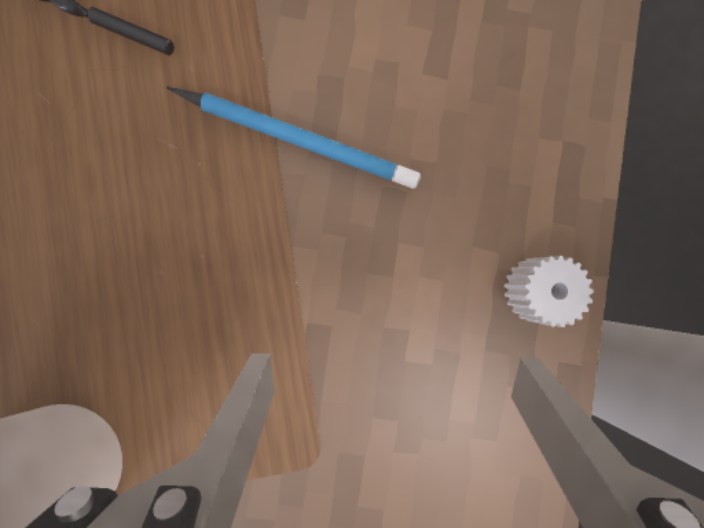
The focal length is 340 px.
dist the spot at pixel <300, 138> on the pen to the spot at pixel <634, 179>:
44.7 inches
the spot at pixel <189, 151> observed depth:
6.9 inches
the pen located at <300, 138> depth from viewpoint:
6.8 inches
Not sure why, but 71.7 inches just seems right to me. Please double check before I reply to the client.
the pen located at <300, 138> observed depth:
6.8 inches
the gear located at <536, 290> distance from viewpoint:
6.5 inches
